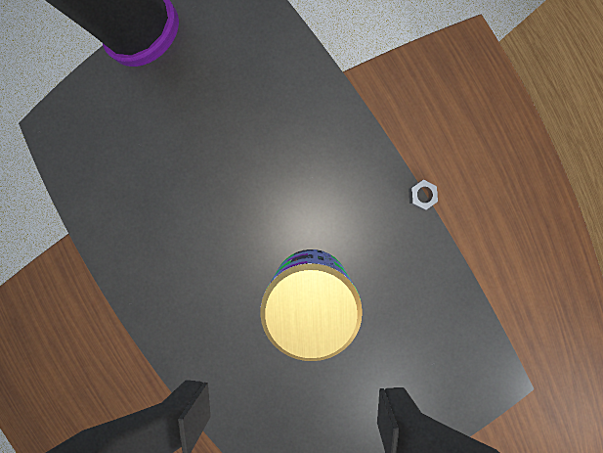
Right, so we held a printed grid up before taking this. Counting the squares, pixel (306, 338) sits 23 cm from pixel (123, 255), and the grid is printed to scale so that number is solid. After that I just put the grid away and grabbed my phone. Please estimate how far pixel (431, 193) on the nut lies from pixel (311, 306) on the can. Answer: 17.7 cm
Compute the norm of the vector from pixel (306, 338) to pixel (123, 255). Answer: 23 cm
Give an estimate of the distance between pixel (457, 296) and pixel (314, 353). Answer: 18.7 cm
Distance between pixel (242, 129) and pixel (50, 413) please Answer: 44.4 cm
